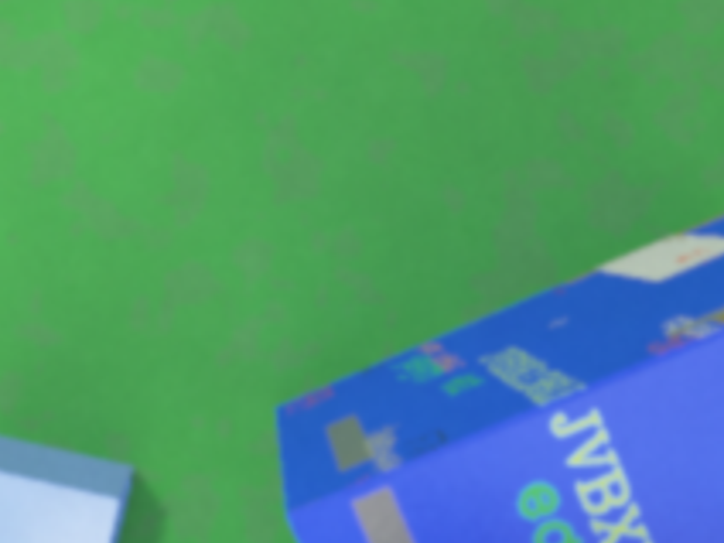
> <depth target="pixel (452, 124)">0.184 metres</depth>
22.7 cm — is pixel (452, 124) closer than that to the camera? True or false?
True.
